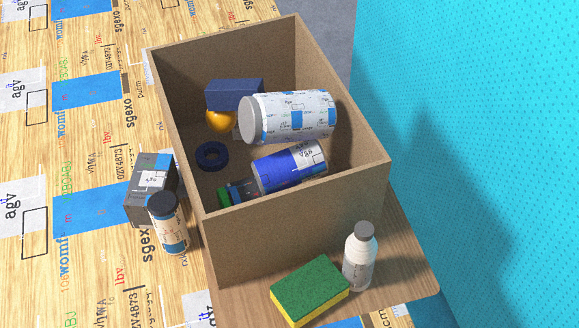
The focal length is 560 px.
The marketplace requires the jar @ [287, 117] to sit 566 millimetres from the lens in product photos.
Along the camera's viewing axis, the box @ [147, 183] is 1010 millimetres out.
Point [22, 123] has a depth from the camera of 1214 millimetres.
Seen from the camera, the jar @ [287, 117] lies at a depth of 882 millimetres.
